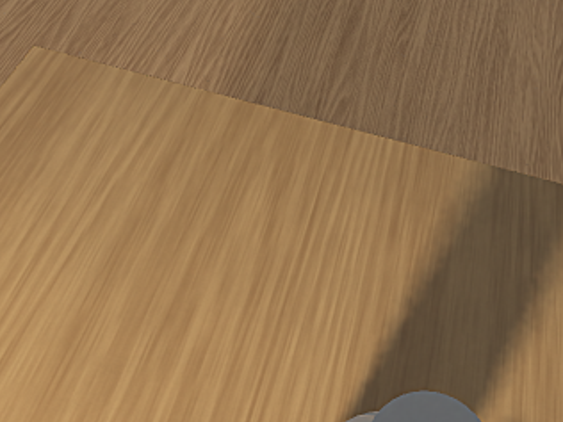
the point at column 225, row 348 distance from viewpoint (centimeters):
31.6
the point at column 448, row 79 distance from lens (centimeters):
161.2
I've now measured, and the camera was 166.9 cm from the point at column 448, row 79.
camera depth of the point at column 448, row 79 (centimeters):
166.9
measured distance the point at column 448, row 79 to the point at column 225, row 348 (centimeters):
148
